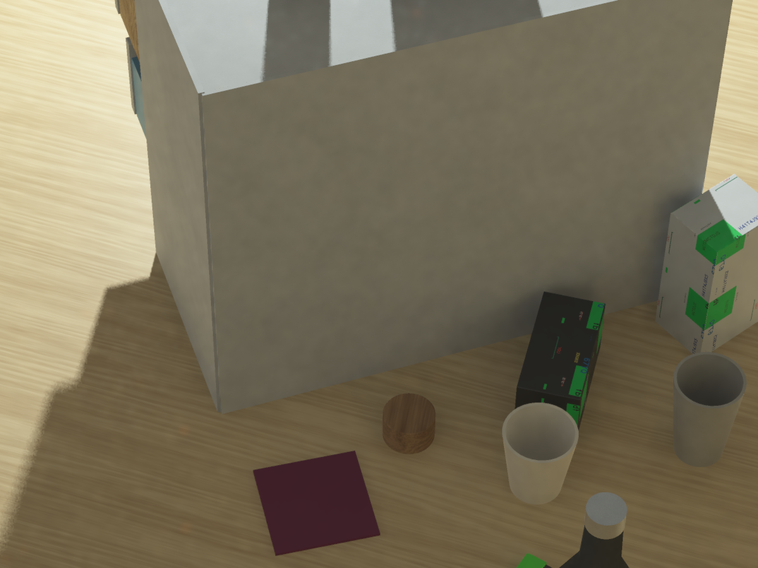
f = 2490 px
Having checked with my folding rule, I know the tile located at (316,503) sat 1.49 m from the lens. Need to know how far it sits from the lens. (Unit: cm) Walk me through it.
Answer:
Depth = 149.0 cm (given)
There's nothing to calculate: the depth is 149.0 cm.
